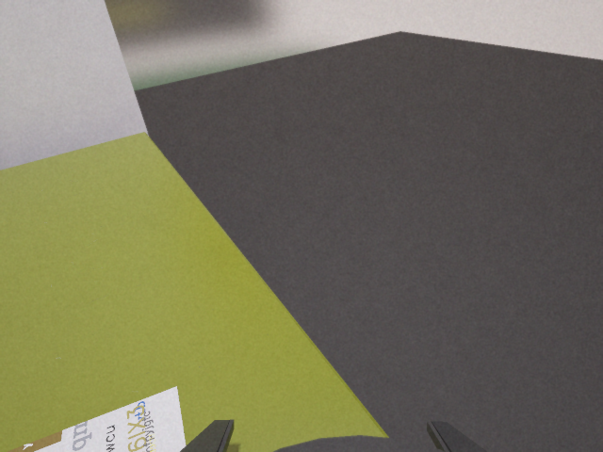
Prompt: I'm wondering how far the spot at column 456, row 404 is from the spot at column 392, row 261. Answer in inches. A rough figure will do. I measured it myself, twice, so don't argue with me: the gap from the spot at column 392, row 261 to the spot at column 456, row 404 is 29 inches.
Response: 29 inches.

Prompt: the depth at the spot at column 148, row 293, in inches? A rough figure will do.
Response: 11 inches.

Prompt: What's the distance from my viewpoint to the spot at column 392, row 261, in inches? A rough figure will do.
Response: 74 inches.

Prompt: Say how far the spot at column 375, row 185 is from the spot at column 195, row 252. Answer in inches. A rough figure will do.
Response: 89 inches.

